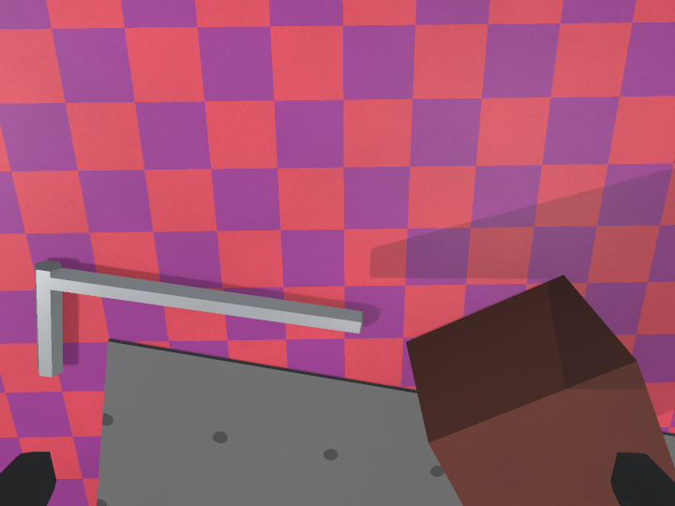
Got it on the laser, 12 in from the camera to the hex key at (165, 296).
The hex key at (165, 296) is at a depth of 12 in.
